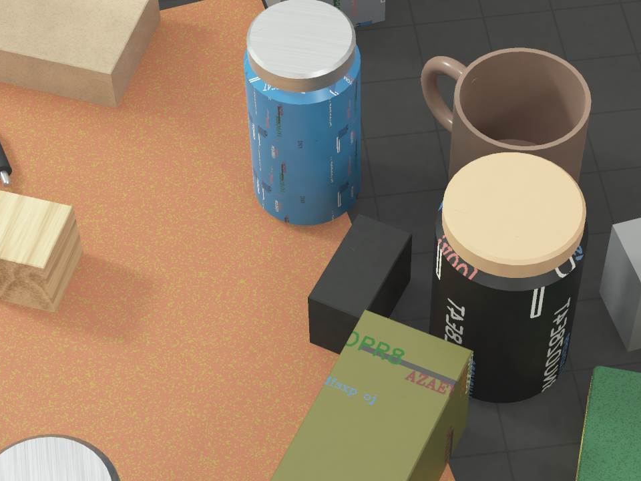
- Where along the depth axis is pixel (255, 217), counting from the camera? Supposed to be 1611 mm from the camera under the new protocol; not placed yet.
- Roughly 1024 mm
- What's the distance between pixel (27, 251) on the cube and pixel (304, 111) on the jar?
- Roughly 178 mm
